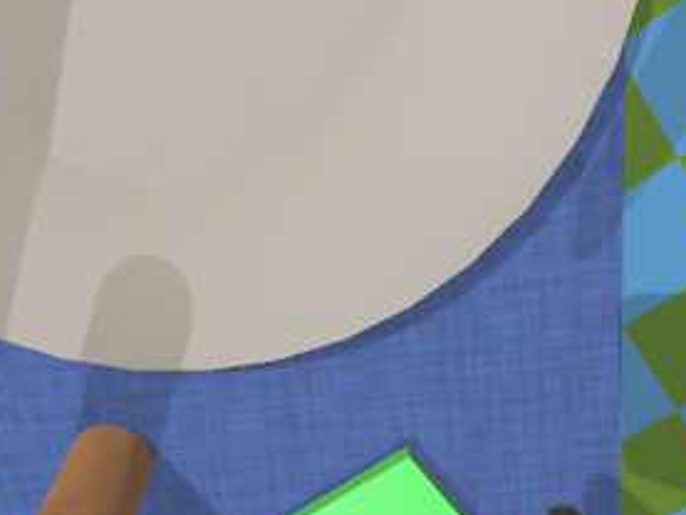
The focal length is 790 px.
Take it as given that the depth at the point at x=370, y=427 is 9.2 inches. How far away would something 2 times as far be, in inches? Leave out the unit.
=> 18.4
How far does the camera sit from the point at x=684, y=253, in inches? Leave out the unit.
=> 8.5
